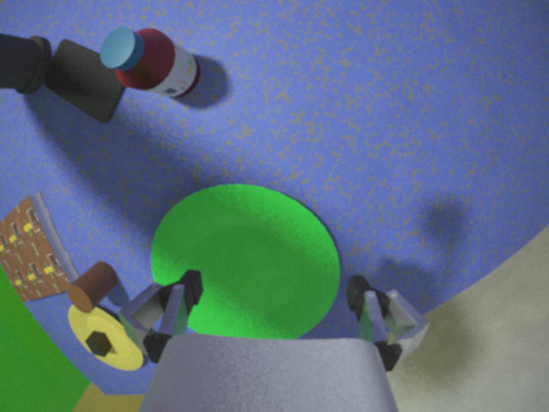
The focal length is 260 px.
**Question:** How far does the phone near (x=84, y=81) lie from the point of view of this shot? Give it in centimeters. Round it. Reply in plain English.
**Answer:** Roughly 23 centimeters.

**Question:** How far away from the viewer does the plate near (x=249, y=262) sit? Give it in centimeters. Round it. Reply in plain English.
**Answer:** The depth is 29 centimeters.

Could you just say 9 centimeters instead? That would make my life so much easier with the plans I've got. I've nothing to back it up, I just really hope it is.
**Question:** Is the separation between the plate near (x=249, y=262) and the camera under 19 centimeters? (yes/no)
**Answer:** No.

